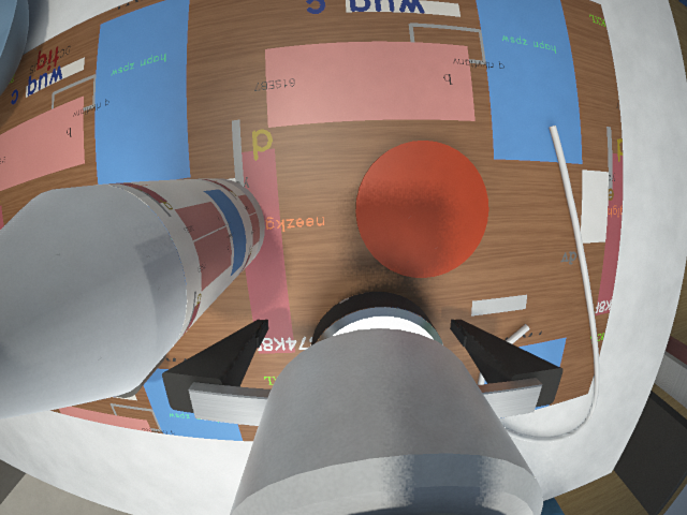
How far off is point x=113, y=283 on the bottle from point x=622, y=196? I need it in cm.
31.6
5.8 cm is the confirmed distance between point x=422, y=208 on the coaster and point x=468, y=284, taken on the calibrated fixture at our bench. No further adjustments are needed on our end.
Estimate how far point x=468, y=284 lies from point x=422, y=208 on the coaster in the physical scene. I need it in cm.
5.8
